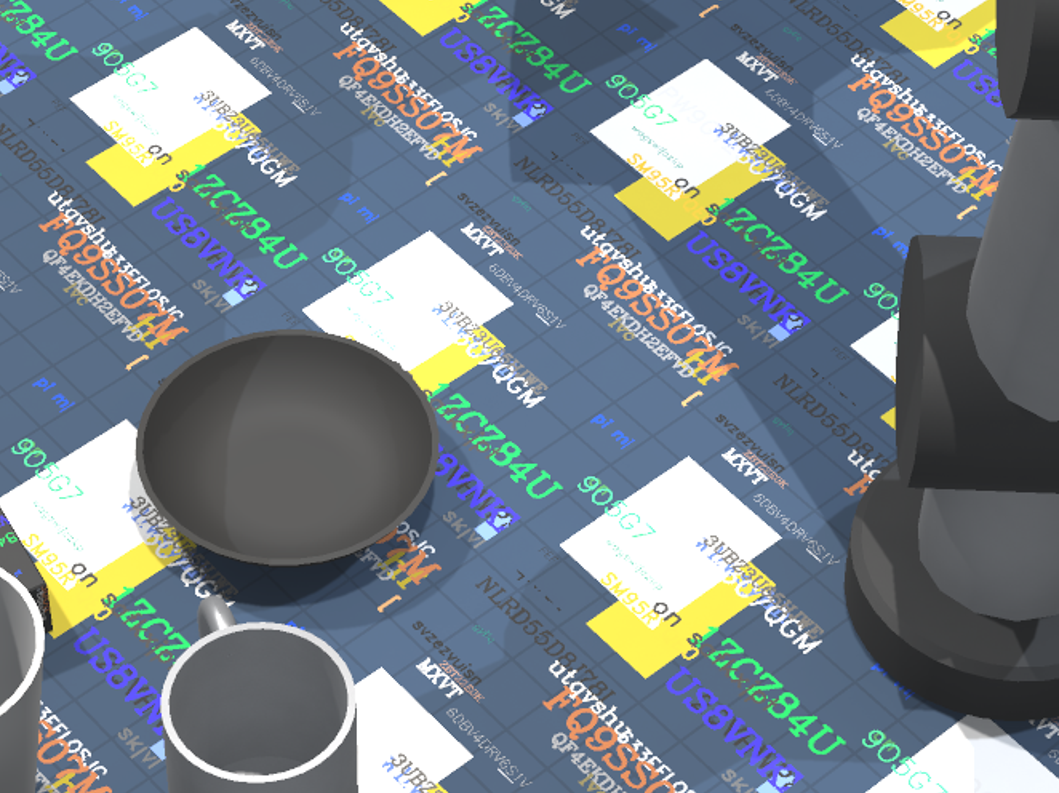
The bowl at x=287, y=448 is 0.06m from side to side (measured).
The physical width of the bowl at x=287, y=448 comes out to 0.06m.
